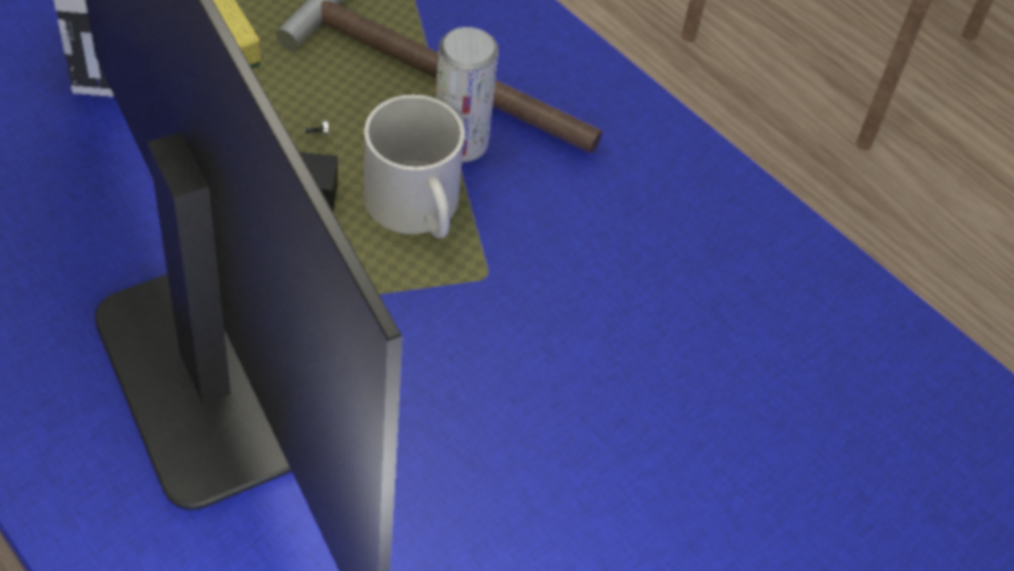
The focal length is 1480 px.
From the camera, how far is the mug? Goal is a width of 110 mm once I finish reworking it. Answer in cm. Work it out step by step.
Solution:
Physical size ~ 8.4 cm
Endpoints: (365, 160), (460, 169)
Size in pixels = sqrt((460 - 365)**2 + (169 - 160)**2) = 95 px
Distance = focal length * physical size / size in pixels = 1480 * 8.4 / 95 = 130.9 cm
